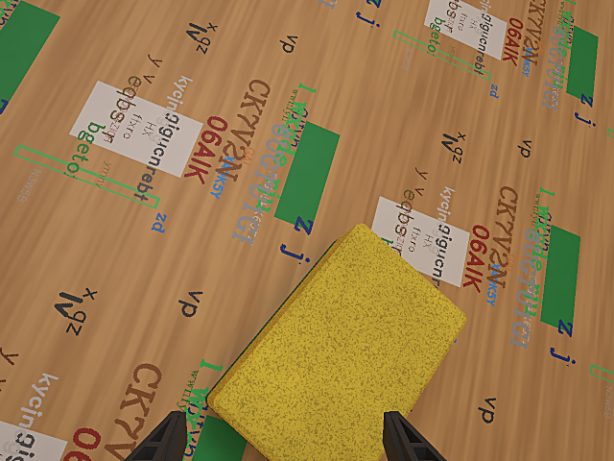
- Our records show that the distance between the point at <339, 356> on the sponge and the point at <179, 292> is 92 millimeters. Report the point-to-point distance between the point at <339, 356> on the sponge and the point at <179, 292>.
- 92 millimeters.
